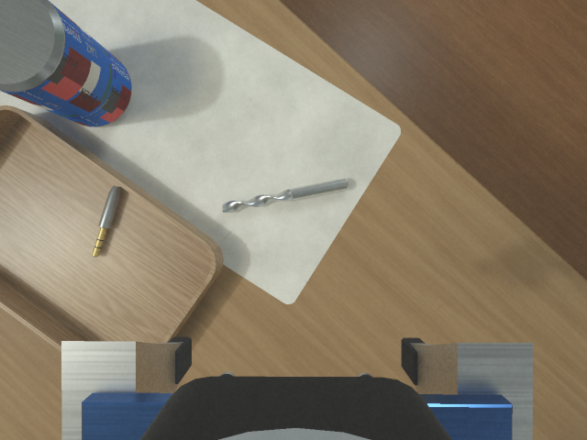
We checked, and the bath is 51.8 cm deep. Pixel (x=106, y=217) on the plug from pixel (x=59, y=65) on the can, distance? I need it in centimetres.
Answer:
~14.1 cm
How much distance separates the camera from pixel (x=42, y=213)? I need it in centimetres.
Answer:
~36.9 cm
